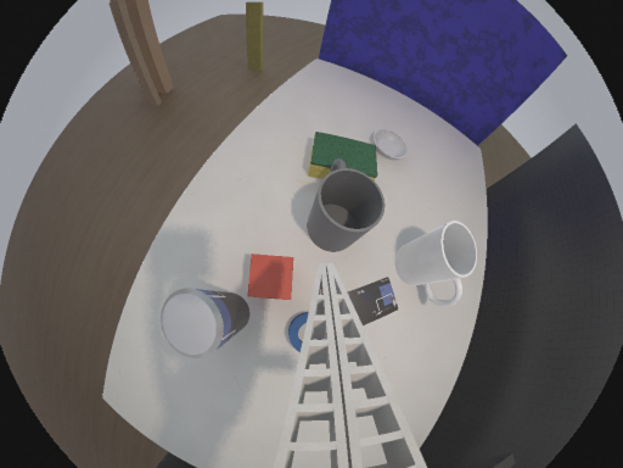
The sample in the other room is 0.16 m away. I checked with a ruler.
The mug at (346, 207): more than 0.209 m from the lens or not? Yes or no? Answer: Yes
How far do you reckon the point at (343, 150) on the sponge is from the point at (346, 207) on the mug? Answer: 0.09 m
